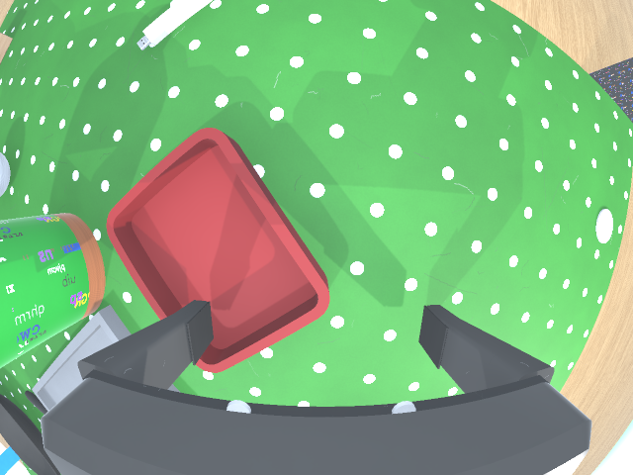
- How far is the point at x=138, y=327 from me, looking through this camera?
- 0.137 metres
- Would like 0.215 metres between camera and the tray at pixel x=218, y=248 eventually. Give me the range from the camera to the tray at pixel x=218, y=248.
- 0.127 metres
